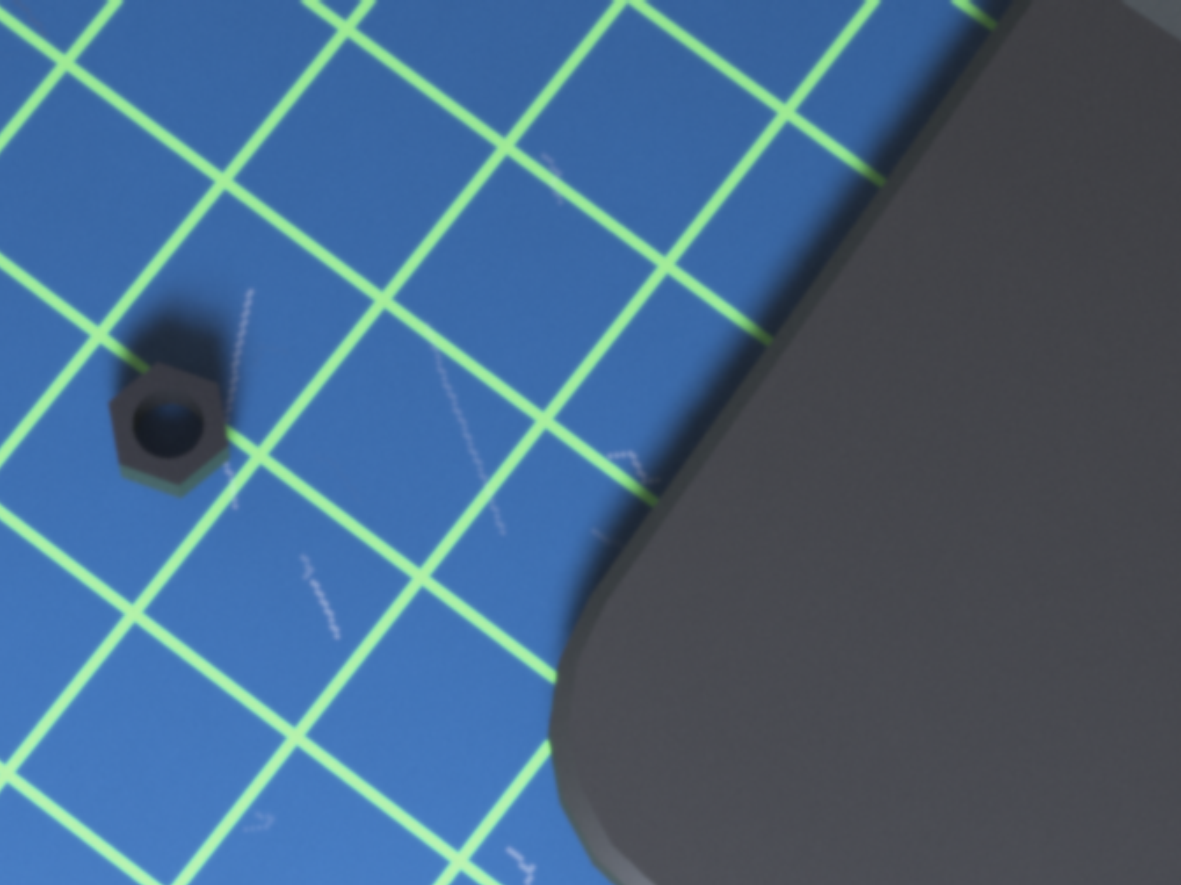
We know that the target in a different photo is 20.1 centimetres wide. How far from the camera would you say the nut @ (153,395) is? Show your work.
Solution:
True size ≈ 1.3 cm
Opposite edges: (114, 439), (223, 420)
Apparent size = √((223 − 114)² + (439 − 420)²) = 111 px
Focal length ≈ 3900 px
Distance = focal length × true size ÷ apparent size = 3900 × 1.3 ÷ 111 = 45.7 cm
